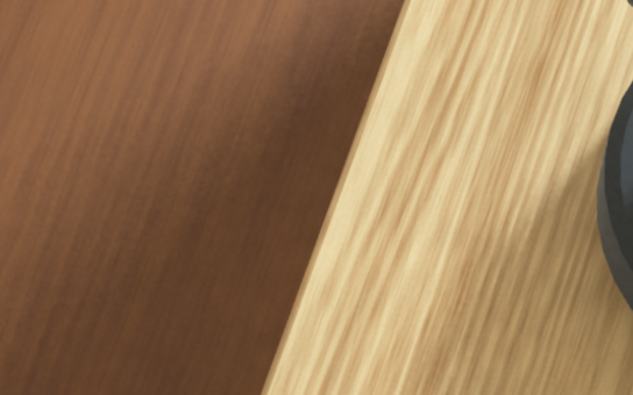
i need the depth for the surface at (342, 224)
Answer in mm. The depth is 791 millimeters.
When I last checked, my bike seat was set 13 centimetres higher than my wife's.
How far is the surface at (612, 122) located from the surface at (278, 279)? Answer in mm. roughly 871 millimeters
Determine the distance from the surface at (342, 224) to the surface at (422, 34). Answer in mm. About 61 millimeters, straight-line.
